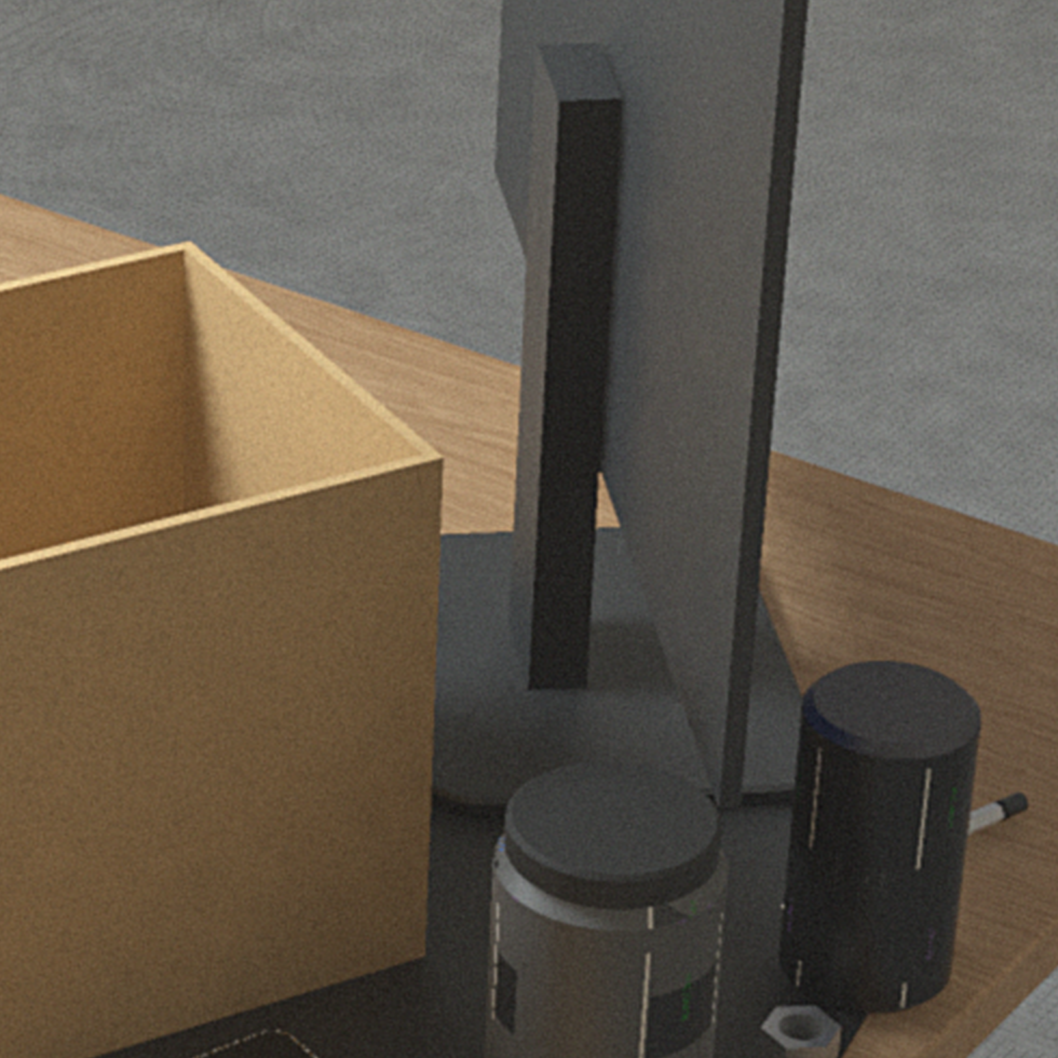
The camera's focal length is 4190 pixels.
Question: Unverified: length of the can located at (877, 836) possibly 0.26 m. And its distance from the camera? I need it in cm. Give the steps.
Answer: Actual size ≈ 13.3 cm
Opposite edges: (858, 1010), (897, 660)
Size in pixels = √((897 - 858)² + (1010 - 660)²) = 352 px
Depth = focal length · actual size / size in pixels = 4190 · 13.3 / 352 = 158.3 cm
